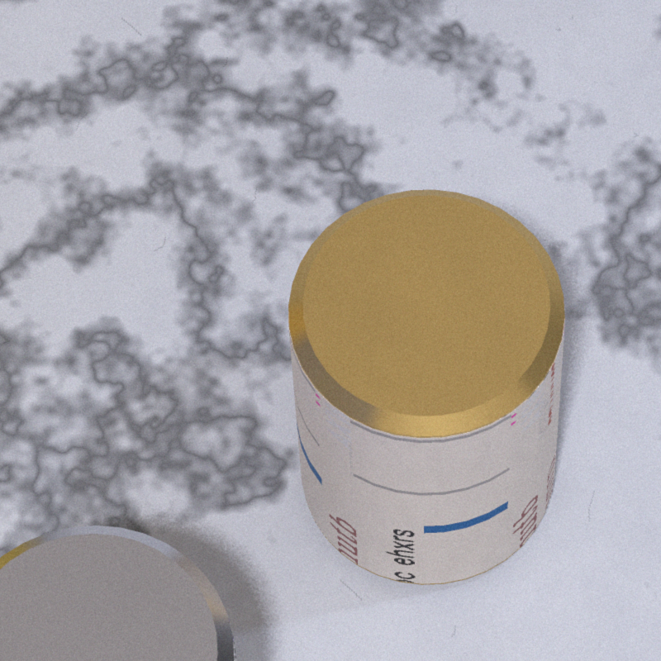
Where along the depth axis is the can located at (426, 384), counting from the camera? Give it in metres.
0.962 metres.

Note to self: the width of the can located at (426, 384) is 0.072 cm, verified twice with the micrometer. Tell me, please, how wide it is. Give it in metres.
It looks closer to 0.072 metres, so I'd double-check that 0.072 cm.

